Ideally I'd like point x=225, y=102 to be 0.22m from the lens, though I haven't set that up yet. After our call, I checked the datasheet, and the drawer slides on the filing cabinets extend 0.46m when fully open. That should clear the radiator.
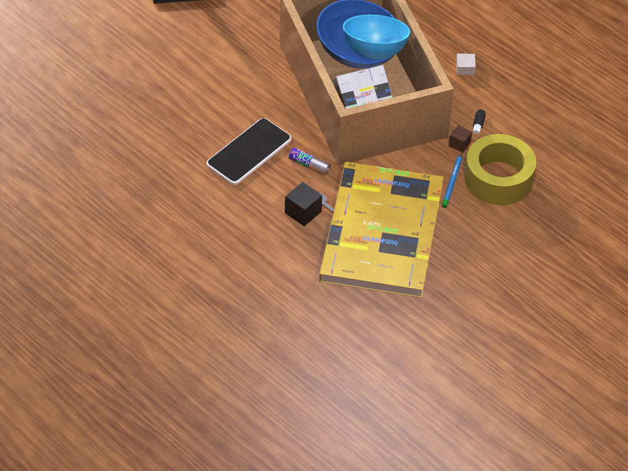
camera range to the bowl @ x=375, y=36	3.41m
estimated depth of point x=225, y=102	3.43m
